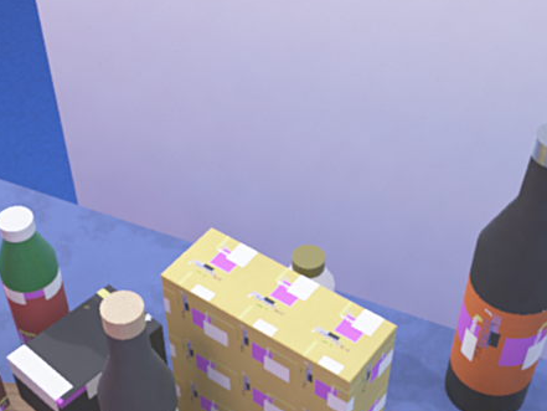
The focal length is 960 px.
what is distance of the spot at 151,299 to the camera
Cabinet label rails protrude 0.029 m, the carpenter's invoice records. ~0.972 m.
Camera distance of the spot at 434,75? ~1.057 m.
